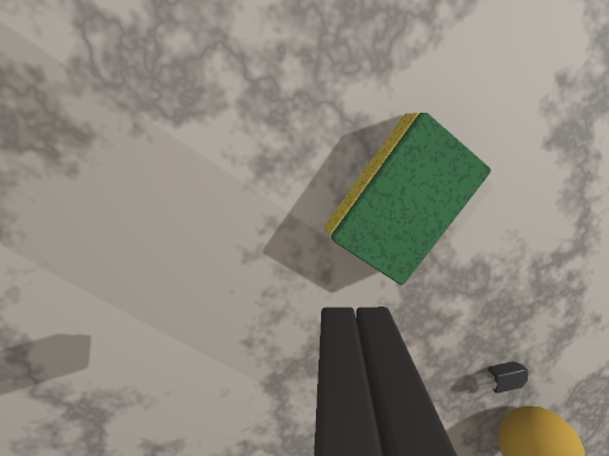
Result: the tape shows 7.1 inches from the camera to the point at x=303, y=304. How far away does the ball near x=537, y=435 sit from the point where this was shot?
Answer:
7.6 inches
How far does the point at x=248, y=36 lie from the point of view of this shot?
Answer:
5.6 inches
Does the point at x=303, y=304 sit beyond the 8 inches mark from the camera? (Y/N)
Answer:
N
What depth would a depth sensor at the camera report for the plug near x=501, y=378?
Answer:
8 inches
